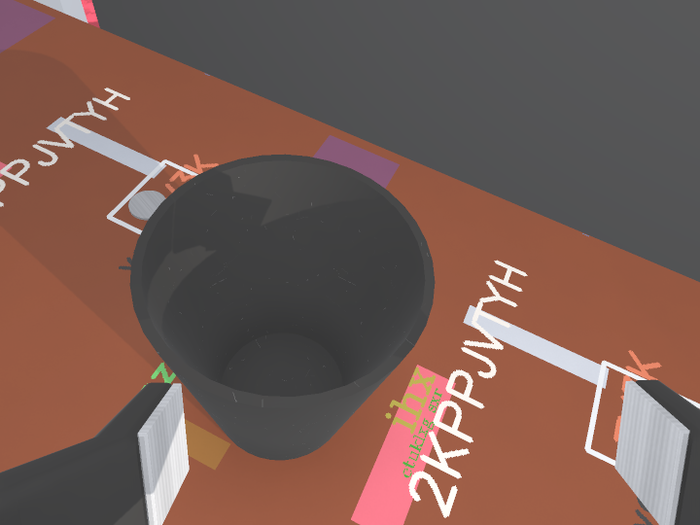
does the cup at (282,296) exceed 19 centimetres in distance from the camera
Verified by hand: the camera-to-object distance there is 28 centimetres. yes
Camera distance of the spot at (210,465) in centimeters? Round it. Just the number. 27
